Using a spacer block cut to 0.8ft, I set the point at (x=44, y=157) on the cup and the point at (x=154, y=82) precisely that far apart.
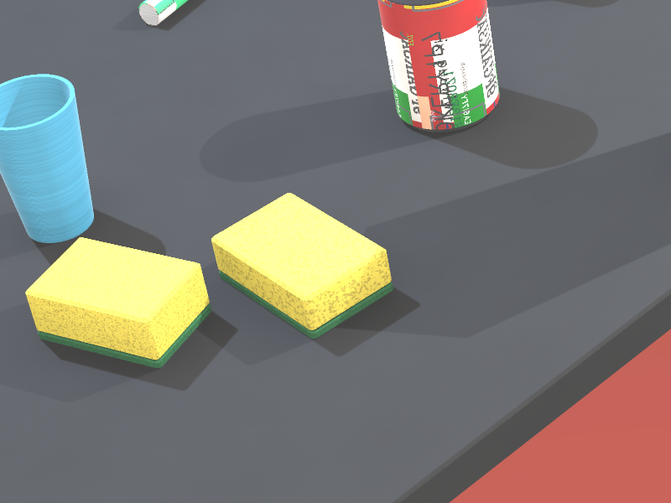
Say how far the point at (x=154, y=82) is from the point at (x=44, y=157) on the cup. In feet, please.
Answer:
0.8ft
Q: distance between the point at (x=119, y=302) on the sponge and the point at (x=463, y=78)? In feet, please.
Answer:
1.1ft
